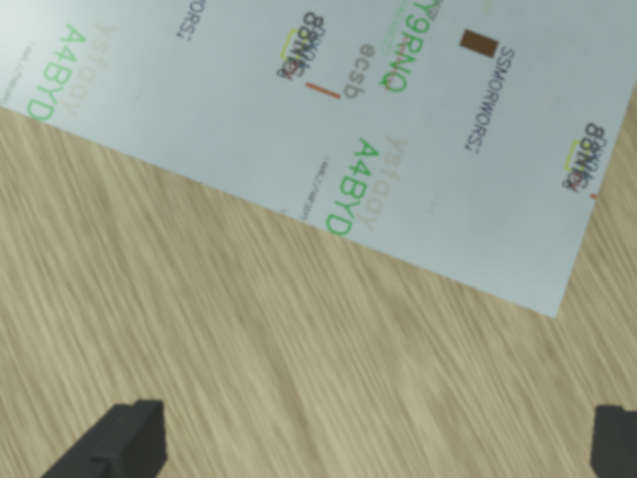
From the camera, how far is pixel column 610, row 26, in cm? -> It's about 25.2 cm away.
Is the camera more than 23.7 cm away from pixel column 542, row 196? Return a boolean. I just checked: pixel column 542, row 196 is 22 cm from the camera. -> False
